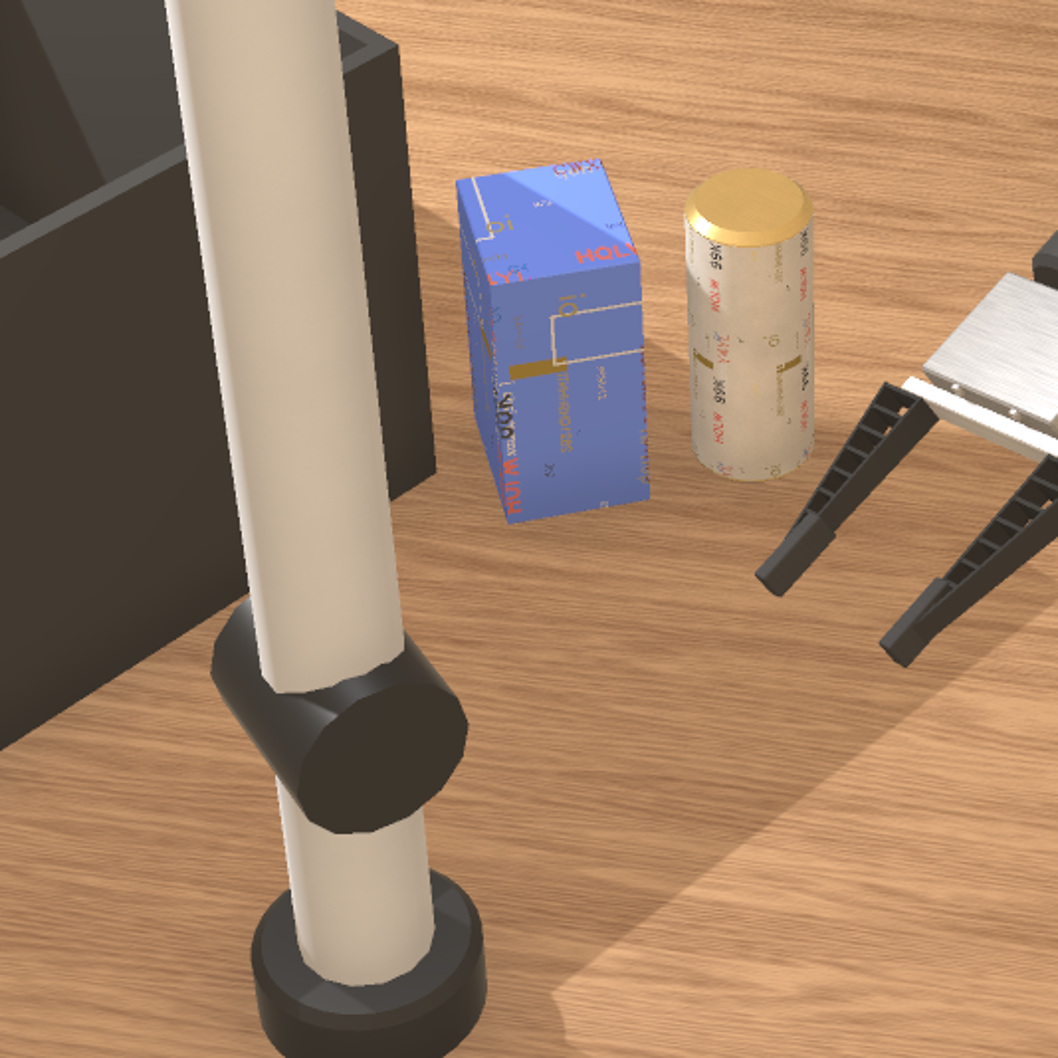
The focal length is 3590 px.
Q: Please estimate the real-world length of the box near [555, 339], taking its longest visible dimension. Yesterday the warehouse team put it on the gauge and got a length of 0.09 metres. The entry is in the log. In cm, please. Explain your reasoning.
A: Physical span ~ 9.0 cm (as stated)
No estimate is needed, so the answer is 9.0 cm.
